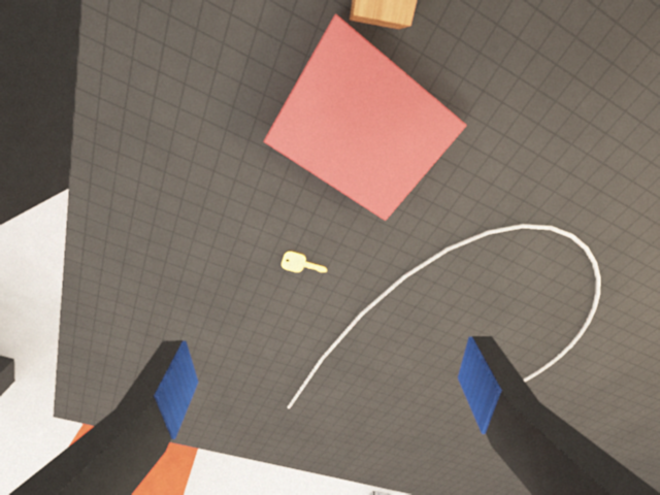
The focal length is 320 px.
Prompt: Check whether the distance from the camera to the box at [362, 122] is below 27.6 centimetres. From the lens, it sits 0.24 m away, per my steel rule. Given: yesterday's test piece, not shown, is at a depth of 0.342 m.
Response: Yes.

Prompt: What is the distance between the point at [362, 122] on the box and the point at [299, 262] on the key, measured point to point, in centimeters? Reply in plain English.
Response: Taking depth into account, the point at [362, 122] on the box and the point at [299, 262] on the key are 15 centimetres apart.

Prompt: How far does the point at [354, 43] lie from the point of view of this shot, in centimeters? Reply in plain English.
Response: The distance from the camera to the point at [354, 43] is 21.4 centimetres.

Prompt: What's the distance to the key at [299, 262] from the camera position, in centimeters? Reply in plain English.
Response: The depth at the key at [299, 262] is 32.8 centimetres.

